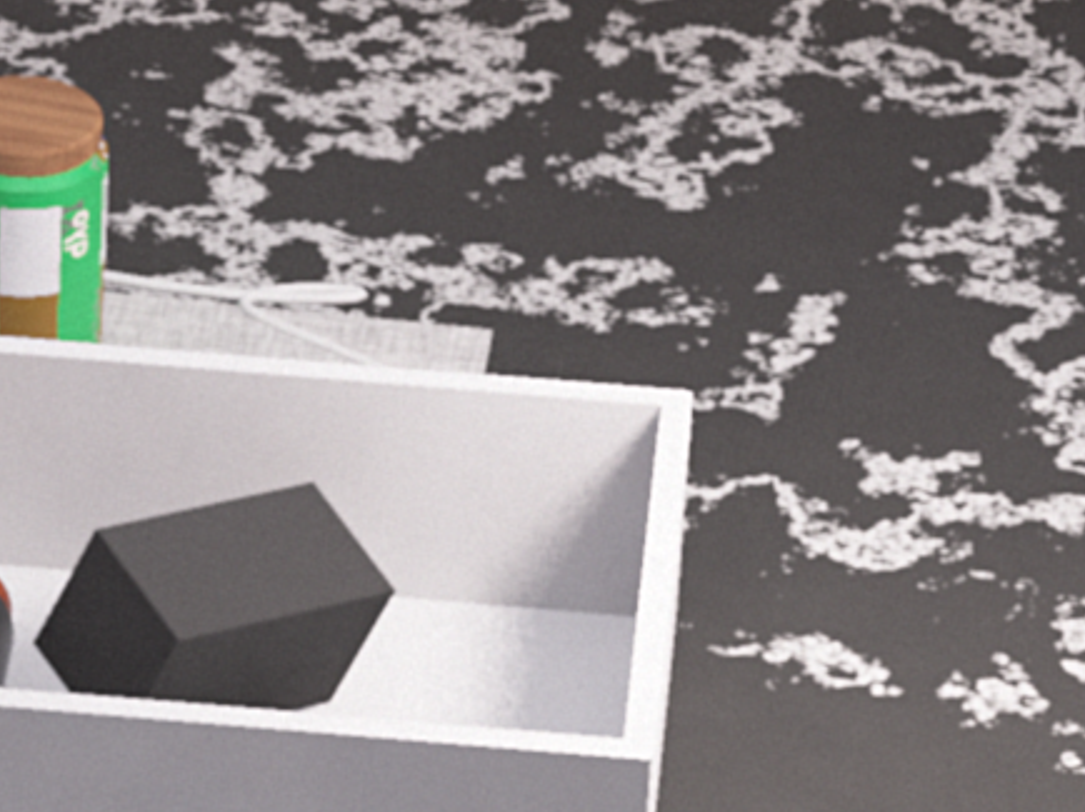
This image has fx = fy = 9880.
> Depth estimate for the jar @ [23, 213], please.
4.65 m
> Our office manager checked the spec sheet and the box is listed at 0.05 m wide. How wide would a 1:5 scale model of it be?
0.01 m
